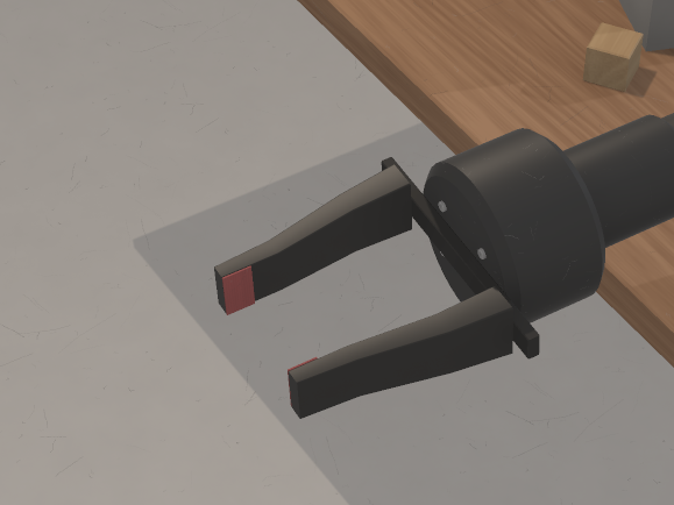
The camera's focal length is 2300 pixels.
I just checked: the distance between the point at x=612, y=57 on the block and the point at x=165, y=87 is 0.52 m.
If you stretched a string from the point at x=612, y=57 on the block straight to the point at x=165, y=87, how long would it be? 0.52 m.
